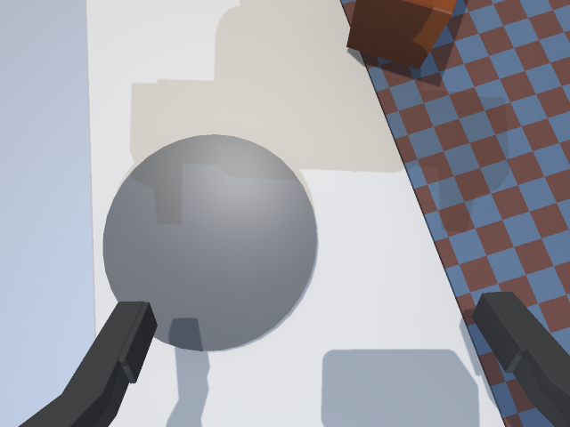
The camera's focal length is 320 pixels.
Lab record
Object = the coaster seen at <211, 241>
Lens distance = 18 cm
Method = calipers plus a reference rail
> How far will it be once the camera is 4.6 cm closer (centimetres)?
13.4 cm
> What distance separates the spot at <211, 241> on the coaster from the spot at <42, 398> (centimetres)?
110.6 cm
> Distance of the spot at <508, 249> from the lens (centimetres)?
17.4 cm
